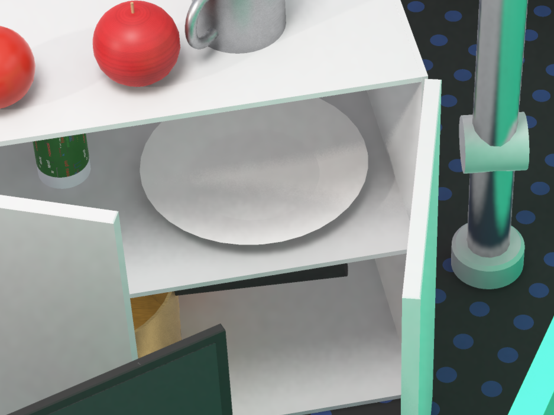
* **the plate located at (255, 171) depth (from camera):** 1.9 meters
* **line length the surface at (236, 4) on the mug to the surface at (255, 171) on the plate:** 0.27 meters
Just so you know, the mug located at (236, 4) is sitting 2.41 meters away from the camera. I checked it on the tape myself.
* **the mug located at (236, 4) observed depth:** 2.41 meters
